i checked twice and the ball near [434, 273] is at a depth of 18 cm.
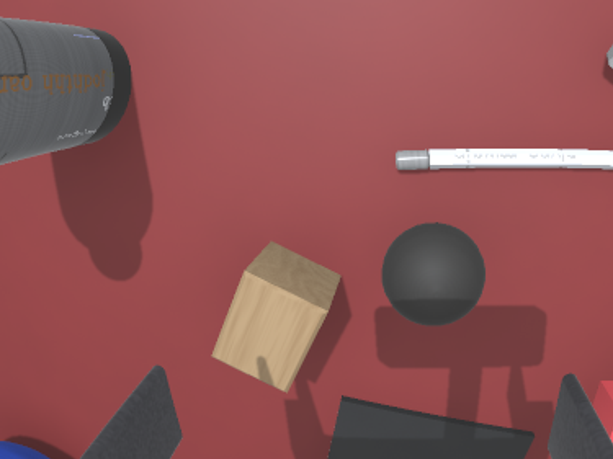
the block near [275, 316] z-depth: 20 cm
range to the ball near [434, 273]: 18 cm
